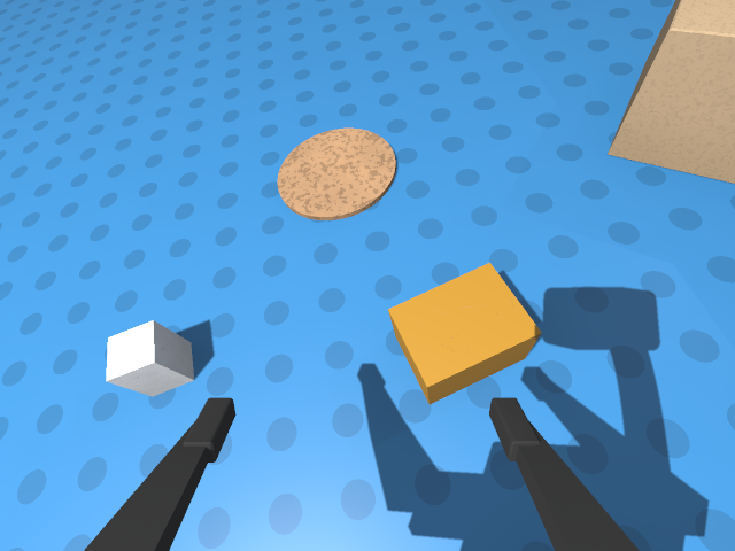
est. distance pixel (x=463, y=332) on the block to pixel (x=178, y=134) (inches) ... 13
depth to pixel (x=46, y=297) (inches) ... 11
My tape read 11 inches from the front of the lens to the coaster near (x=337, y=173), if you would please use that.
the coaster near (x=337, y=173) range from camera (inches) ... 11
